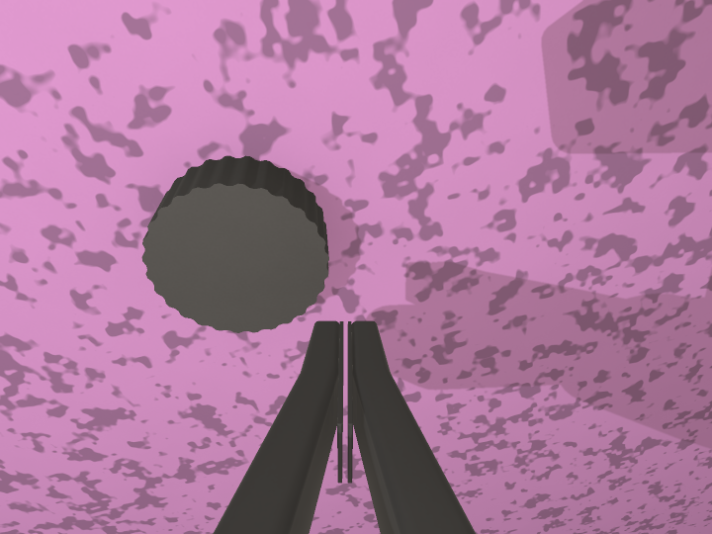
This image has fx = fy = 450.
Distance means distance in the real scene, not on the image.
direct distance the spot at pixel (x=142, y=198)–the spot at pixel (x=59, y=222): 30mm
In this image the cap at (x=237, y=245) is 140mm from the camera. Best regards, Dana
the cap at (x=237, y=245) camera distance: 140mm
